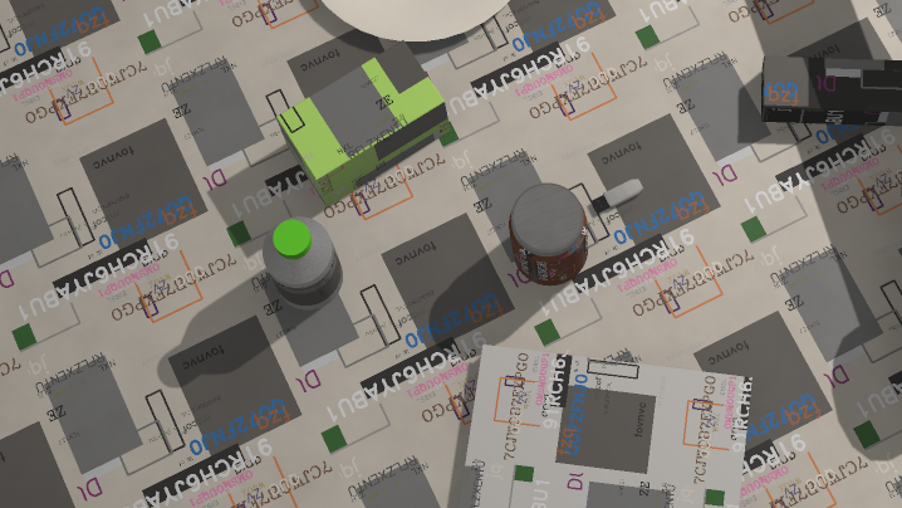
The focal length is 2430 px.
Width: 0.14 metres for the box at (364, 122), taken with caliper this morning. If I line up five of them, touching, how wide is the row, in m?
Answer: It works out to 0.7 metres.
